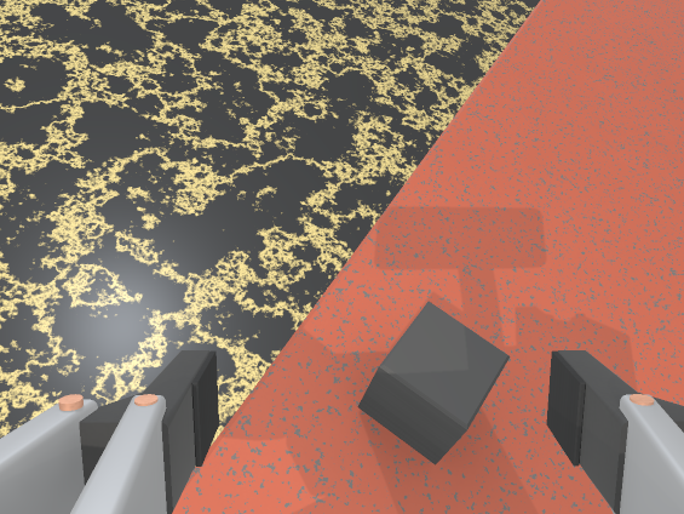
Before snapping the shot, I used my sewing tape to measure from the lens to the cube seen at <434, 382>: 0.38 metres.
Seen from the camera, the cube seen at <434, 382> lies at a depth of 0.38 metres.
